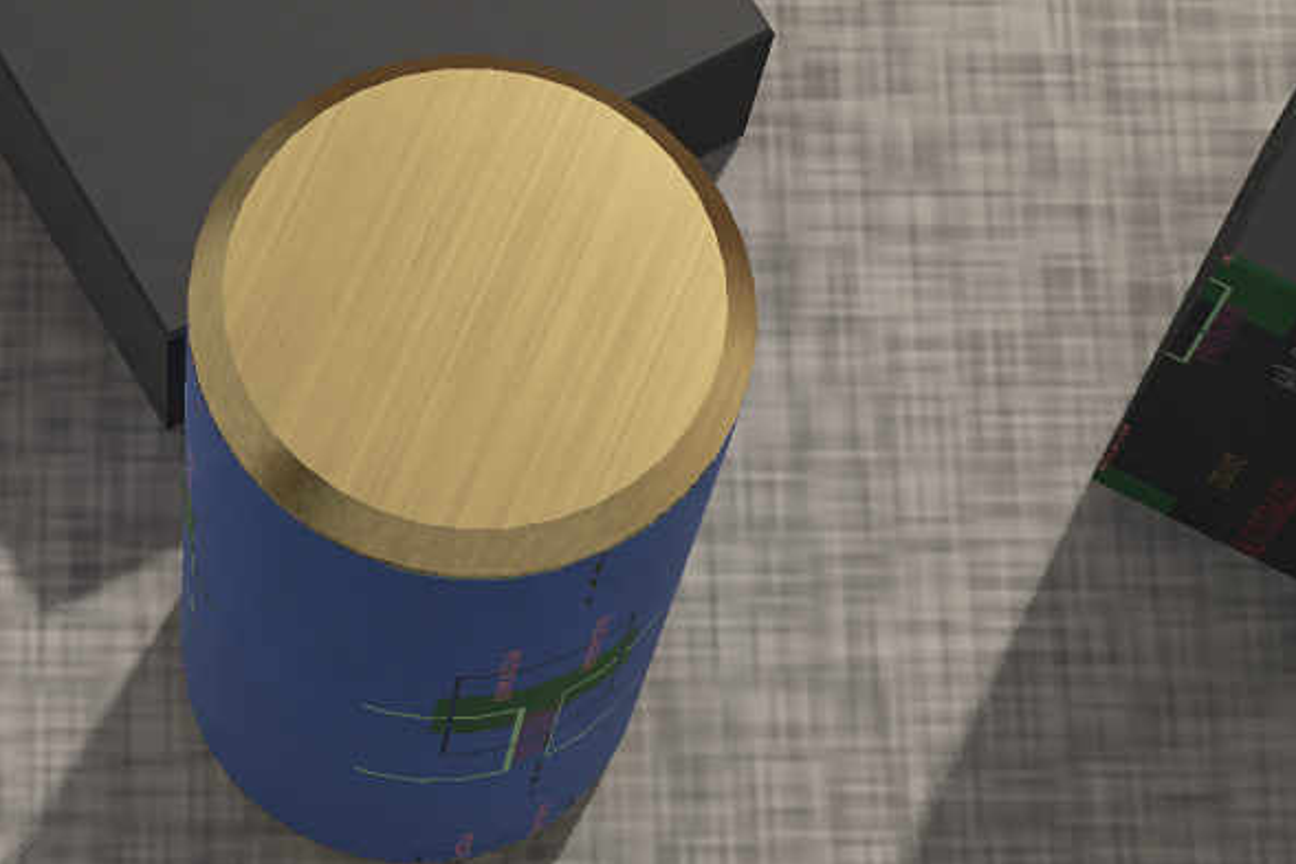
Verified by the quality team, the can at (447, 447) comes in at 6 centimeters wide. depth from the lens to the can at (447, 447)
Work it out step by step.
Actual span = 6.0 cm (given)
Edge pixels: (186, 454), (720, 464)
Apparent span = √((720 − 186)² + (464 − 454)²) = 534 px
Focal length ≈ 3910 px
Depth = focal length × actual span / apparent span = 3910 × 6.0 / 534 = 43.9 cm
